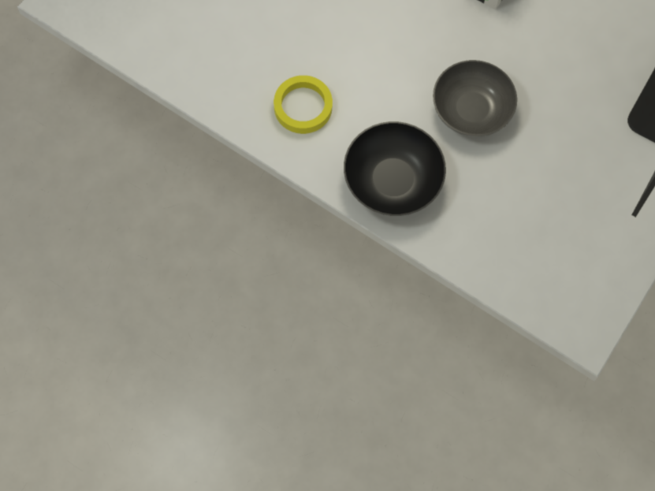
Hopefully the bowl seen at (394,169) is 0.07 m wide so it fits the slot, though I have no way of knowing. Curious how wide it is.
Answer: About 0.17 m.
